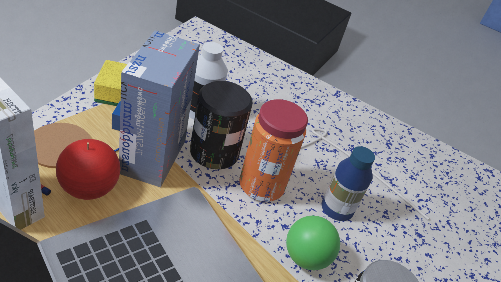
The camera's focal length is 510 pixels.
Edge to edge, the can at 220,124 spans 7 cm.
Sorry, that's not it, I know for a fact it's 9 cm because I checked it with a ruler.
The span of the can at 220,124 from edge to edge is 9 cm.
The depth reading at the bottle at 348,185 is 84 cm.
